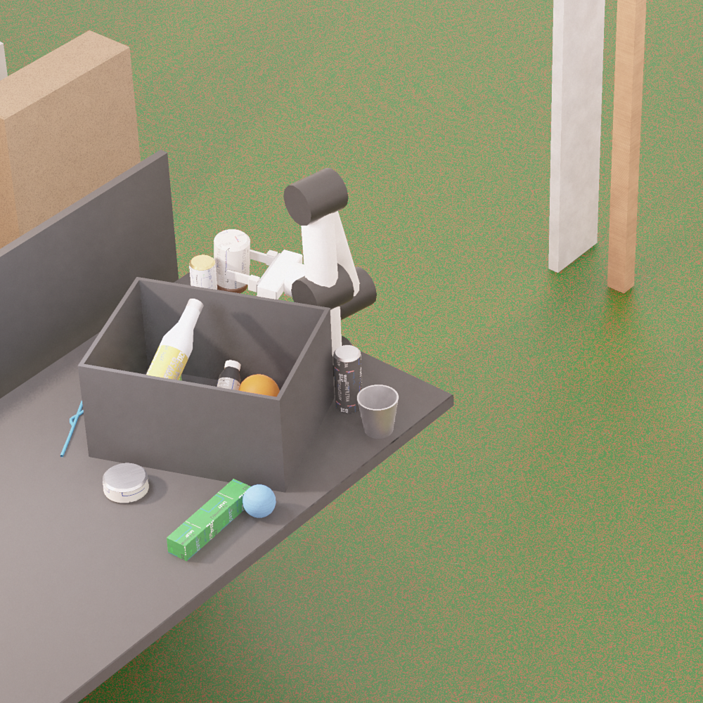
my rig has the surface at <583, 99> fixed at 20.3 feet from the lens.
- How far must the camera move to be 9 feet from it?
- It works out to 11.3 feet.
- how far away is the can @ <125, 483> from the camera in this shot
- The camera is separated from the can @ <125, 483> by 15.4 feet.
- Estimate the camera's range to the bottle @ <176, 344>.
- In camera coordinates, the bottle @ <176, 344> has a depth of 15.6 feet.
